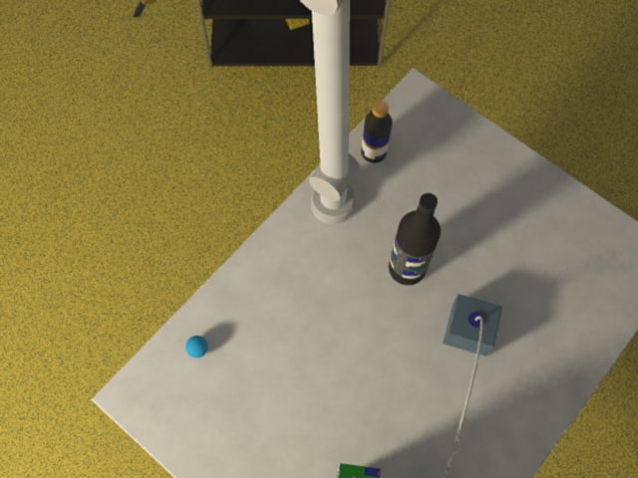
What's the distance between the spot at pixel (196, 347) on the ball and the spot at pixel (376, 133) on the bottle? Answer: 0.54 meters
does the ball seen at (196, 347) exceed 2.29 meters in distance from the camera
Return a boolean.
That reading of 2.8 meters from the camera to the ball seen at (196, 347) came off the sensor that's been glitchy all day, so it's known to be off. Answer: false
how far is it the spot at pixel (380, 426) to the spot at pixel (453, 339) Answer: 0.21 meters
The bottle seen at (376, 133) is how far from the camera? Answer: 1.56 meters
